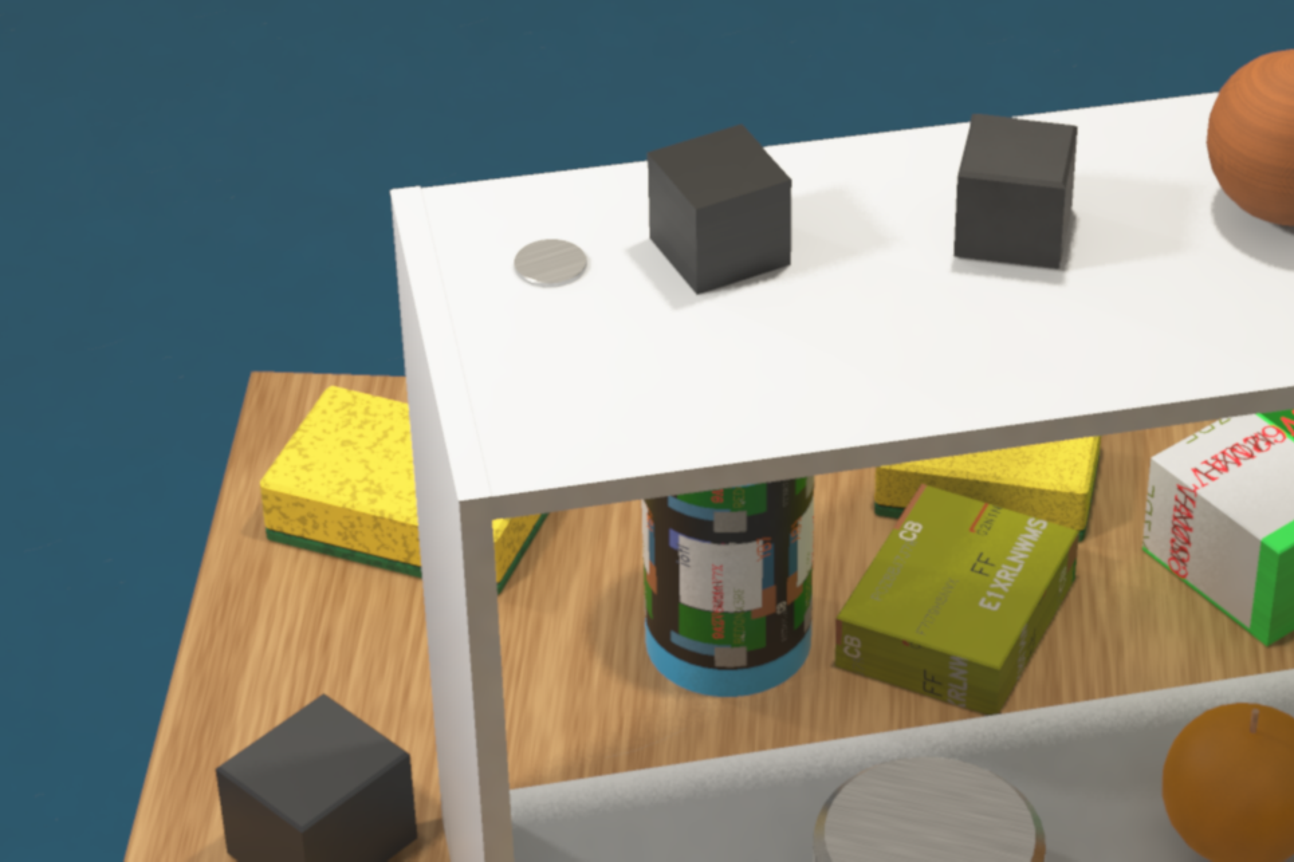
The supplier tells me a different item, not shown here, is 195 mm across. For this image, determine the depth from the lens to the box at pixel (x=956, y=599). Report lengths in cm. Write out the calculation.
Real span: about 7.6 cm
Opposite edges: (867, 570), (1047, 627)
Span in pixels = sqrt((1047 - 867)^2 + (627 - 570)^2) = 189 px
Focal length: about 3450 px
Depth = focal length * real span / span in pixels = 3450 * 7.6 / 189 = 138.7 cm
